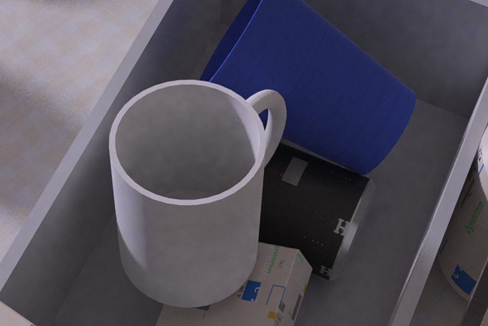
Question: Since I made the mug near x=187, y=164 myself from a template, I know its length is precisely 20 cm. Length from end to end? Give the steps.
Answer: Physical size = 20.0 cm (from the question)
There's nothing to calculate: the length is 20.0 cm.
